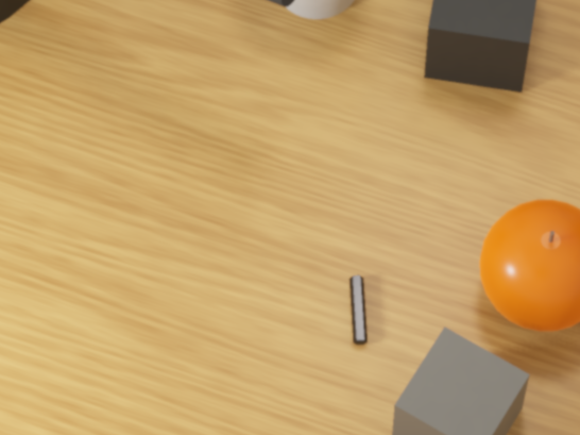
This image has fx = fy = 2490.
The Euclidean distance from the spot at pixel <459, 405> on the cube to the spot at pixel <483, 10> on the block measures 0.23 metres.
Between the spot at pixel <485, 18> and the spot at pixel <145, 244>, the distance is 0.23 metres.
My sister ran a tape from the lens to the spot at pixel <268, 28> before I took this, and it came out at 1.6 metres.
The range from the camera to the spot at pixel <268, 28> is 1.6 metres.
